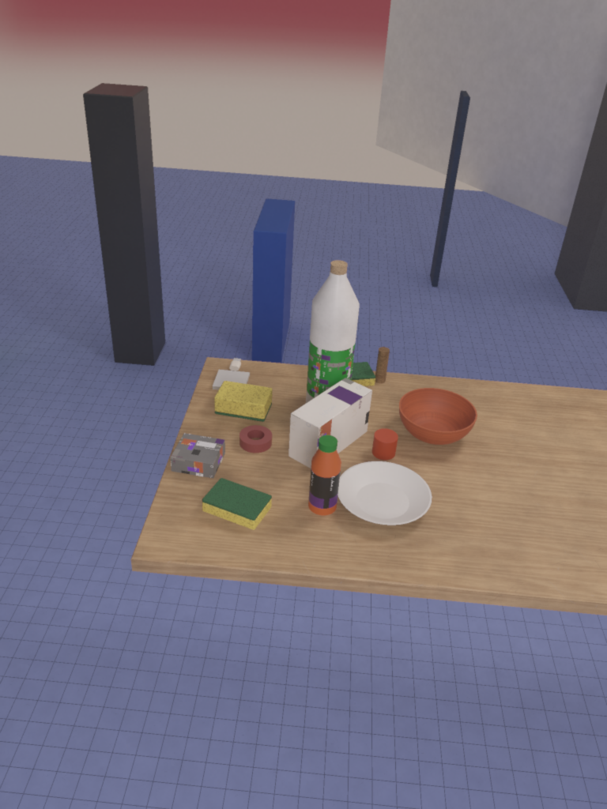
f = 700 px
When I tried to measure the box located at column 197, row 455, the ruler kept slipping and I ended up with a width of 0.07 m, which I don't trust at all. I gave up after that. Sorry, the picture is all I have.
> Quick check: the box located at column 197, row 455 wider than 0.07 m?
Yes.
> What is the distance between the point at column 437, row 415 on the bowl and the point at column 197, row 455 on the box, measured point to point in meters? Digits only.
0.49
